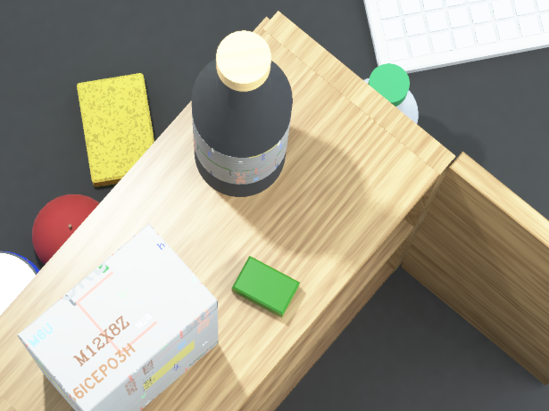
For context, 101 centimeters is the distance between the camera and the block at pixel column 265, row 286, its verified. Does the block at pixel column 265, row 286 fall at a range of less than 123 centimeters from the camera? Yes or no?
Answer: yes
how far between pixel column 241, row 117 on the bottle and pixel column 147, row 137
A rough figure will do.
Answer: 41 centimeters
